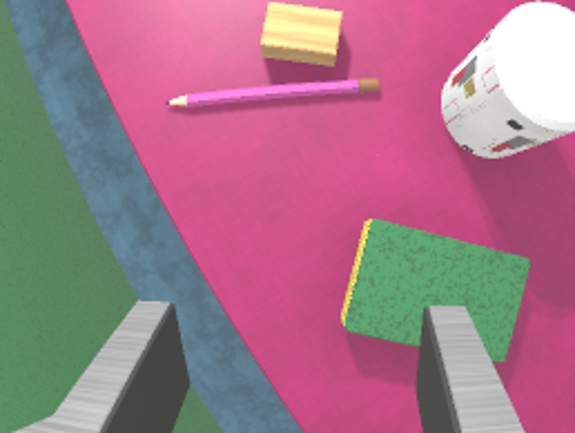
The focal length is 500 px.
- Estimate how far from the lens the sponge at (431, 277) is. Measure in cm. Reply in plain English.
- 29.5 centimetres or so.
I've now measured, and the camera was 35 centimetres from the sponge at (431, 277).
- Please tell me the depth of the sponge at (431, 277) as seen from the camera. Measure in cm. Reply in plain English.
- It's 35 centimetres away.
